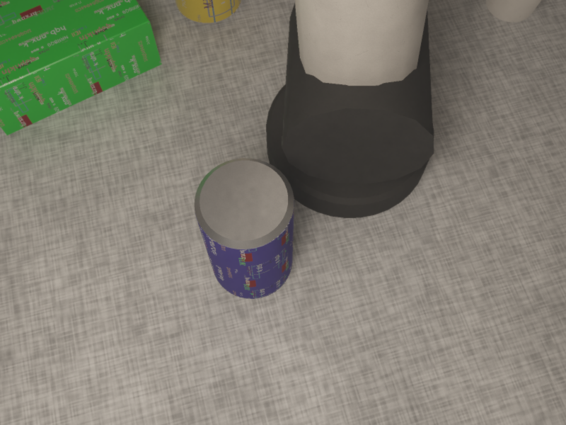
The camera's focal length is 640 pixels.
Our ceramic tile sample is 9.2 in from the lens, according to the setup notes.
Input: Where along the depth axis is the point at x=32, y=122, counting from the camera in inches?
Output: It's 22.8 in away.
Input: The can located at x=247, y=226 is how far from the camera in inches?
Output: Estimated at 16.1 in.
